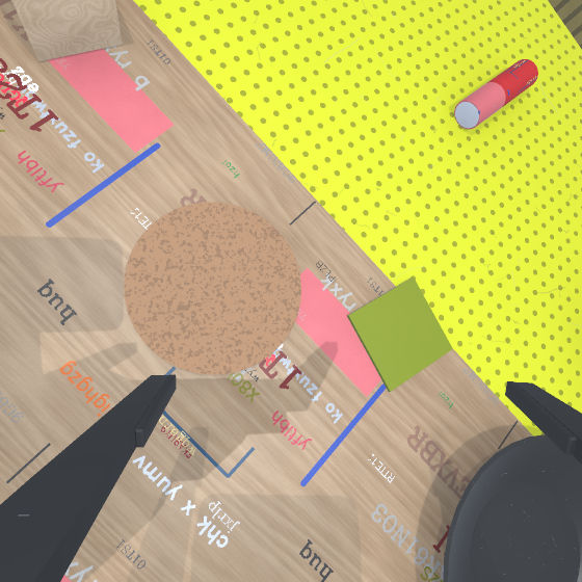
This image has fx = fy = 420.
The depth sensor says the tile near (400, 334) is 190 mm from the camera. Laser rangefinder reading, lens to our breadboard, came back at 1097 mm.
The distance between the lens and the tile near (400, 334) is 190 mm.
